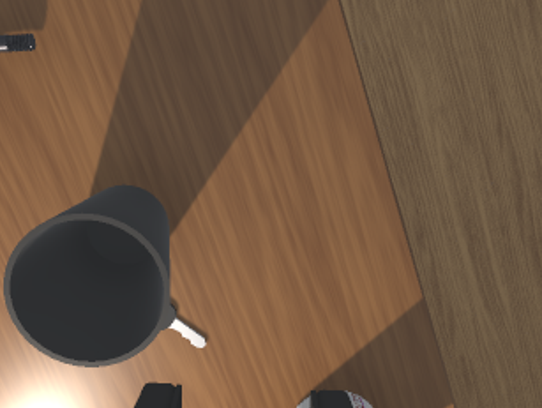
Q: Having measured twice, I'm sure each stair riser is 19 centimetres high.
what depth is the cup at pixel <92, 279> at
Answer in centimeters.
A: 33.9
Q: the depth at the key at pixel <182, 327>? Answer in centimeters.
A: 38.3
